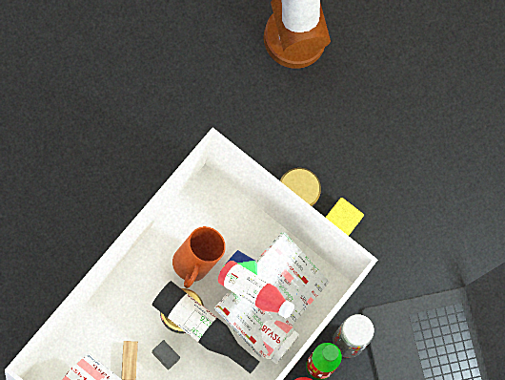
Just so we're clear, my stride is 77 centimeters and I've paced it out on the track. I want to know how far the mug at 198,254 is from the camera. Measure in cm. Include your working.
Real size ≈ 7.1 cm
Opposite edges: (183, 243), (211, 268)
Size in the image = √((211 - 183)² + (268 - 243)²) = 38 px
Focal length ≈ 1840 px
Depth = focal length · real size / size in the image = 1840 · 7.1 / 38 = 343.8 cm
